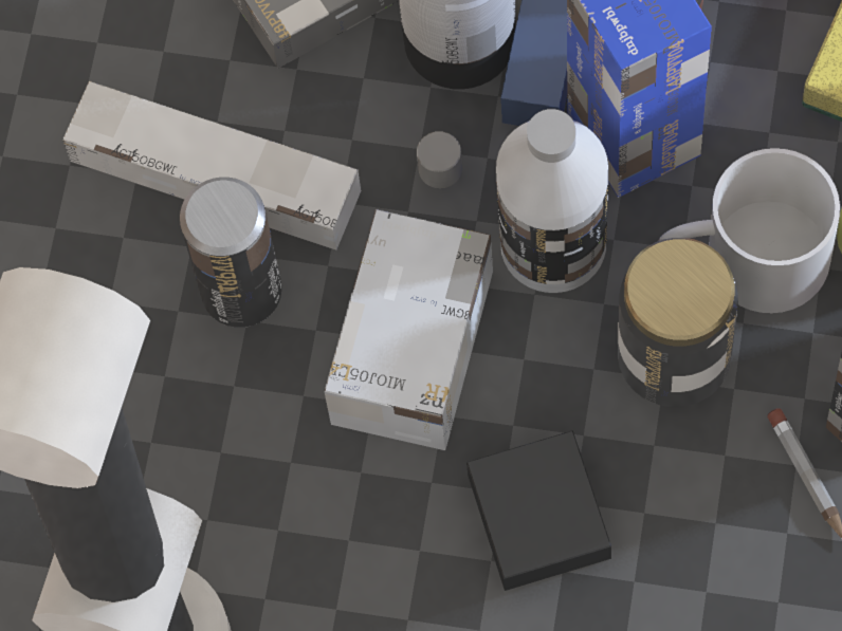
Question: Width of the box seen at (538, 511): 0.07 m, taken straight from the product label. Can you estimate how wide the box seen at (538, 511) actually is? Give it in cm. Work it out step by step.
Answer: Actual span ≈ 7.0 cm (your figure)
Answer: 7.0 cm
